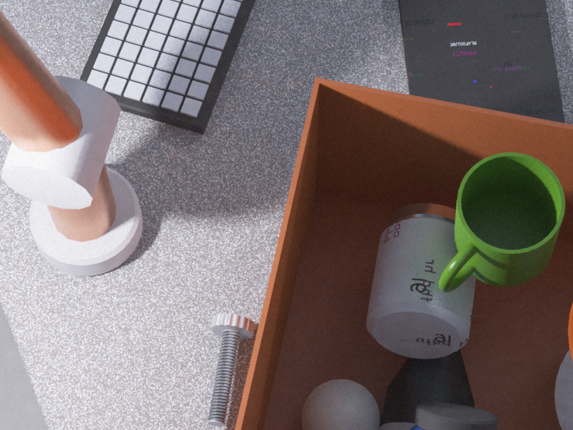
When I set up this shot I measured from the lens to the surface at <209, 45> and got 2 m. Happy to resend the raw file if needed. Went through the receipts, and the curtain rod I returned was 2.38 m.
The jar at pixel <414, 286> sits 1.68 m from the camera.
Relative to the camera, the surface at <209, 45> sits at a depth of 2 m.
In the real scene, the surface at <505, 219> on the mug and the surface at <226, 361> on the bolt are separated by 0.38 m, point to point.
